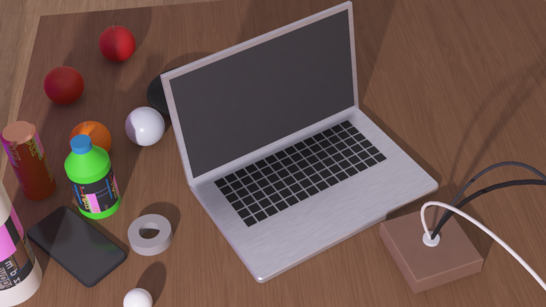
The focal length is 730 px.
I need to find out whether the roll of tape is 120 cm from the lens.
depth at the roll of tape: 109 cm.
